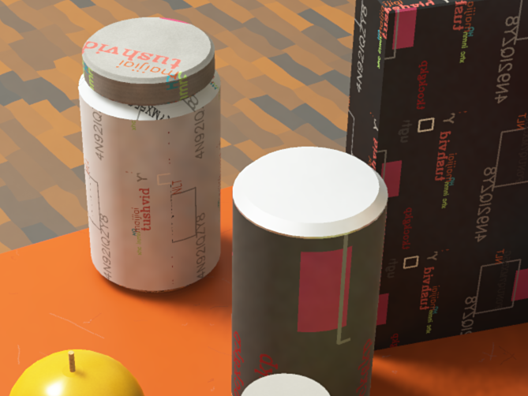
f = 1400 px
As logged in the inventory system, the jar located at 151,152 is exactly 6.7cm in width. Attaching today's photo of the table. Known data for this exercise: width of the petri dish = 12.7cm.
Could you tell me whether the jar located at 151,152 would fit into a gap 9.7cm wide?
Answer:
yes
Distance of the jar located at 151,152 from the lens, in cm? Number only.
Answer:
66.6
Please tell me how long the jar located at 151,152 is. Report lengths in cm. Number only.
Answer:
13.7
